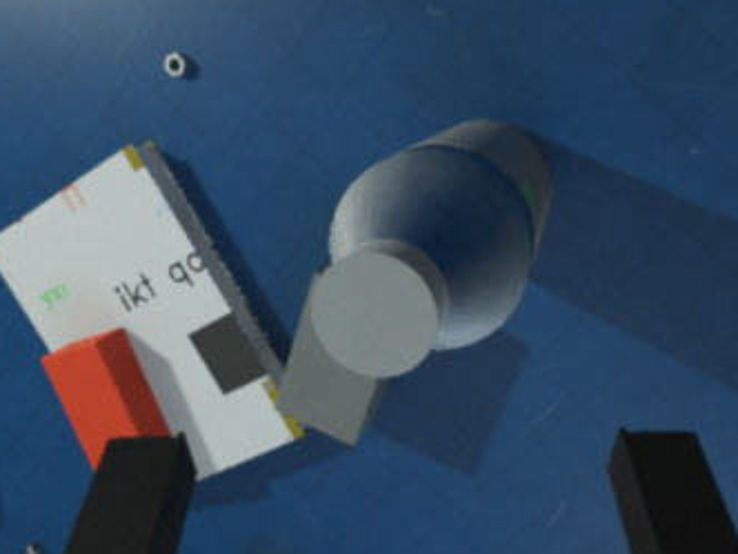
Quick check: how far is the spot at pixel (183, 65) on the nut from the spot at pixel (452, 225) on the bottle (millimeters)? 223 millimeters
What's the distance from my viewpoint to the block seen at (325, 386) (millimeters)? 335 millimeters
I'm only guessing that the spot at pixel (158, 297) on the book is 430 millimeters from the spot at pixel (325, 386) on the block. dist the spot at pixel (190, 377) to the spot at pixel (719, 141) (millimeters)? 287 millimeters
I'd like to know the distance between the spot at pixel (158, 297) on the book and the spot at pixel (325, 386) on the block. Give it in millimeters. 108 millimeters
